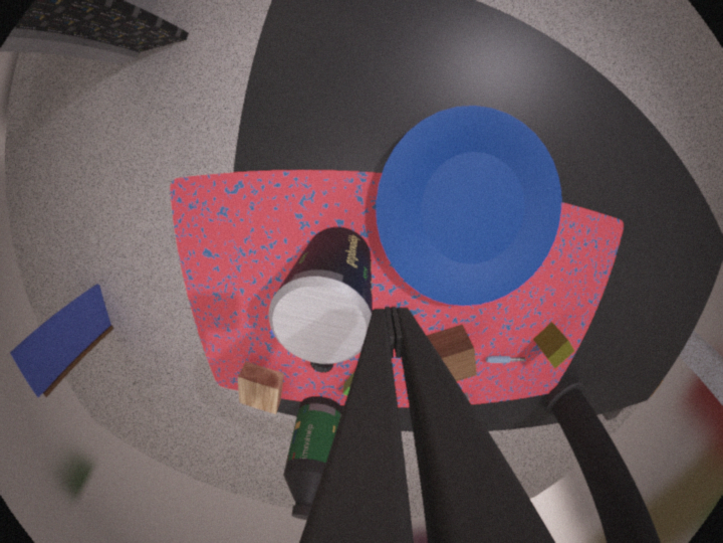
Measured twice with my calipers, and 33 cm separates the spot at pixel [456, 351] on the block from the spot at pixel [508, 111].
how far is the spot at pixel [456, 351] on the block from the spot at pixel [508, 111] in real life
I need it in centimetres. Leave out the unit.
33
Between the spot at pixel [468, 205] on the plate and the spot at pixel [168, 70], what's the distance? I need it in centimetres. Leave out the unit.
194.3
